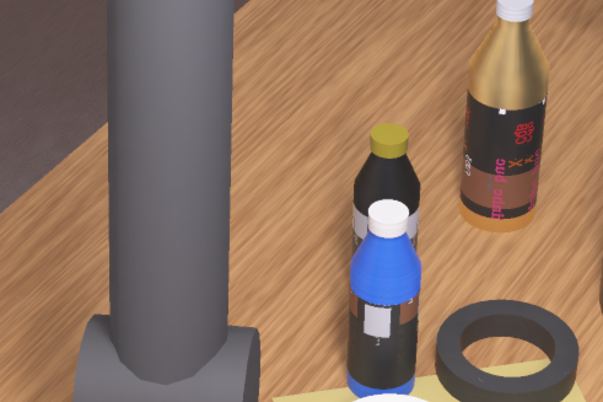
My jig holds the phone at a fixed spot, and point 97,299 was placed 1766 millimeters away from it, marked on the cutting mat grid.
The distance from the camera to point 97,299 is 1766 millimeters.
